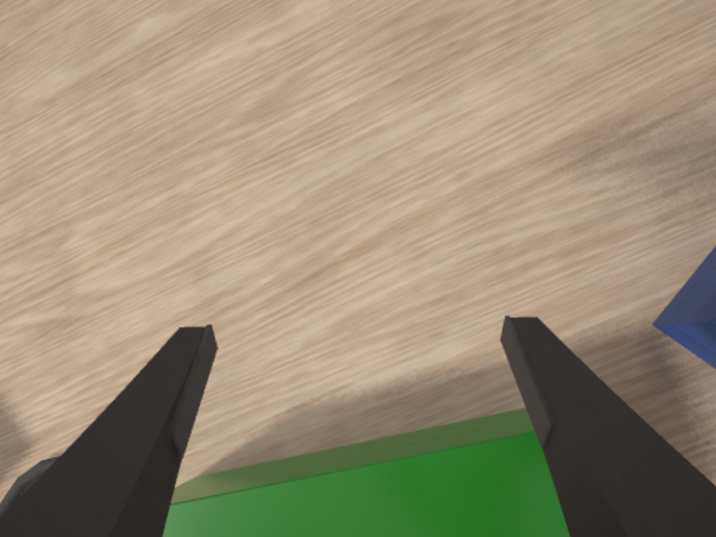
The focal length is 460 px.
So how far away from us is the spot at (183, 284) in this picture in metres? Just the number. 0.24
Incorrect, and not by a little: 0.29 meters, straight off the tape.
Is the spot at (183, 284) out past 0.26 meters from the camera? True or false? True.
